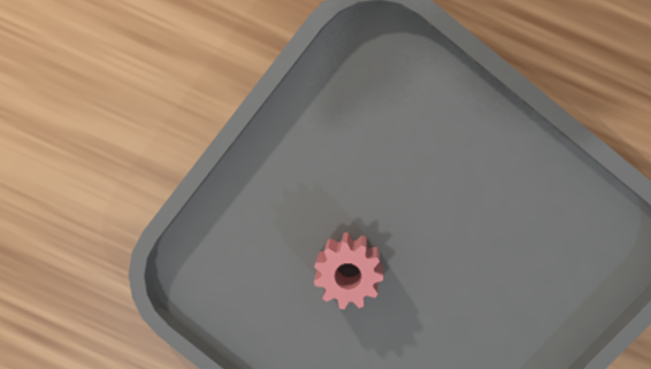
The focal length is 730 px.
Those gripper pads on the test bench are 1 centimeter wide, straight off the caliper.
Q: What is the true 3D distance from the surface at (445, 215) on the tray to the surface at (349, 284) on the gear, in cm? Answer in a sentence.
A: The straight-line distance between the surface at (445, 215) on the tray and the surface at (349, 284) on the gear is 4.7 centimeters.
